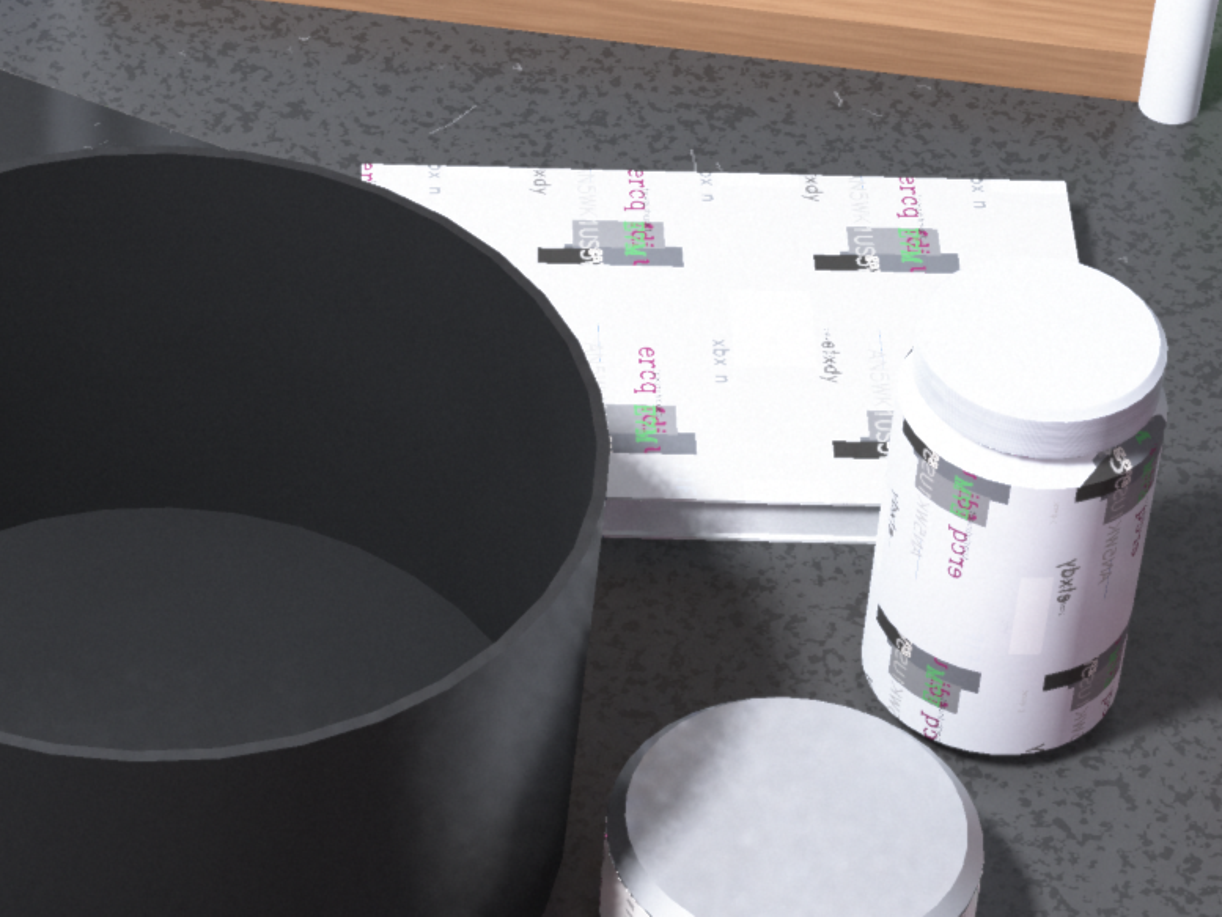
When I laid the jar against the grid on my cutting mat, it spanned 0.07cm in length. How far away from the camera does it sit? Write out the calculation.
0.07cm can't be right, so I'll go by the picture.
Physical span ≈ 12.0 cm
Endpoints: (984, 752), (1051, 258)
Span in pixels = √((1051 − 984)² + (752 − 258)²) = 499 px
Focal length ≈ 4850 px
Depth = focal length × physical span ÷ span in pixels = 4850 × 12.0 ÷ 499 = 116.6 cm
